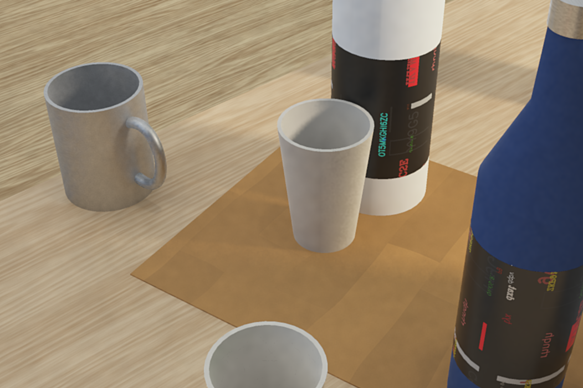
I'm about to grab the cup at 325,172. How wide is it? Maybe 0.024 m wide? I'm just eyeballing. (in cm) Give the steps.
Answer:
Depth: about 69.3 cm
Opposite edges: (283, 168), (364, 182)
Size in the image = sqrt((364 - 283)^2 + (182 - 168)^2) = 82 px
Focal length: about 880 px
Actual size = depth * size in the image / focal length = 69.3 * 82 / 880 = 6.5 cm
